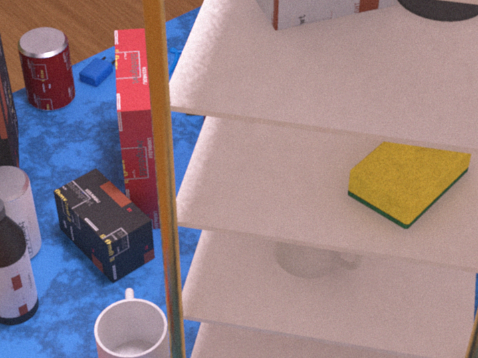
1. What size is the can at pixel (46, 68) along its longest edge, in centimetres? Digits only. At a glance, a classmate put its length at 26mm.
12.6
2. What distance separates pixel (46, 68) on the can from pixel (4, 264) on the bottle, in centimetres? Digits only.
40.1
